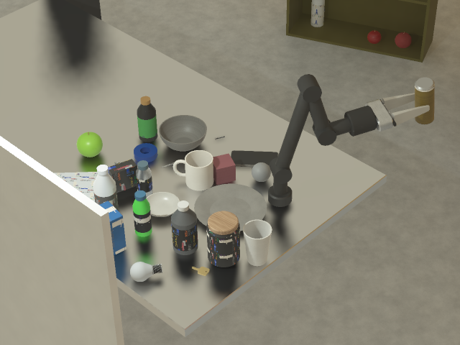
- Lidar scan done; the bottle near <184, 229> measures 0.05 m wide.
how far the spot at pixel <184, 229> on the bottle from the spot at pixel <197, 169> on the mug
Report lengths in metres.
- 0.21 m
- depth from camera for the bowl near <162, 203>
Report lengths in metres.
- 2.22 m
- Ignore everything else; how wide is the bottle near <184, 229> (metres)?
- 0.05 m
